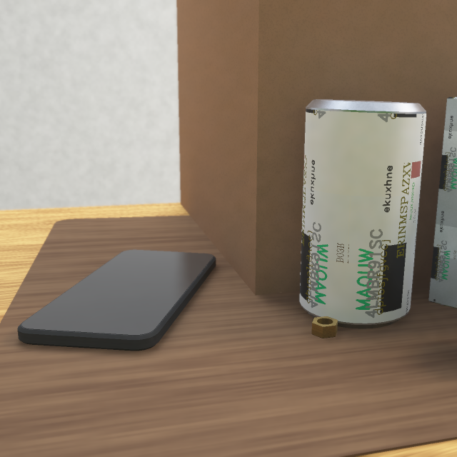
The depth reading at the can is 11.3 inches.
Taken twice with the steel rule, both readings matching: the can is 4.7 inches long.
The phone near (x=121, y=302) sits 12.1 inches from the camera.
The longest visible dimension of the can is 4.7 inches.
